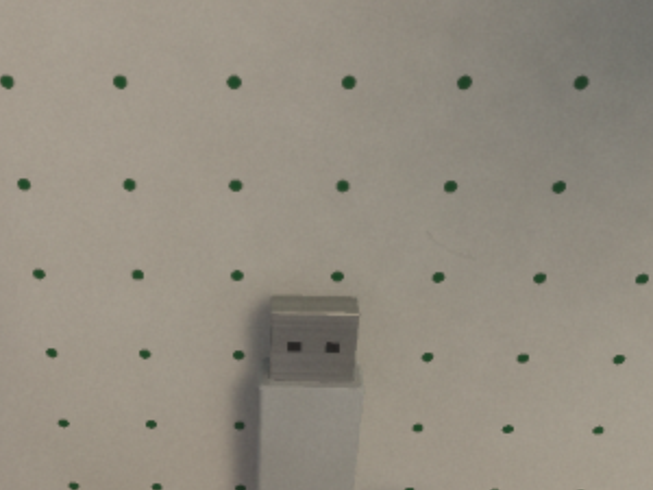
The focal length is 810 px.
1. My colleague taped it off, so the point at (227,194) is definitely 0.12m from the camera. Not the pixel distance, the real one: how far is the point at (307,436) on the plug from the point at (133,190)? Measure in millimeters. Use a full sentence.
Measured in 3D, the distance from the point at (307,436) on the plug to the point at (133,190) is 50mm.
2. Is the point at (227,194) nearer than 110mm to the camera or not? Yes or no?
no
